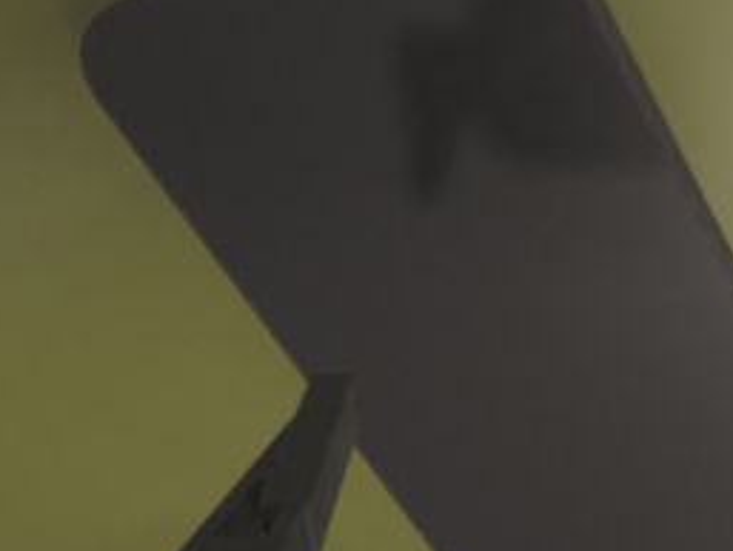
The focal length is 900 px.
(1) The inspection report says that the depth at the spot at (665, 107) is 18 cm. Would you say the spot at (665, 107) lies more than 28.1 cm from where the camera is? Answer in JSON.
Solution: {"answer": false}
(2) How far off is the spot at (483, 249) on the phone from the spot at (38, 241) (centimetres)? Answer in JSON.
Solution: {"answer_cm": 10.5}
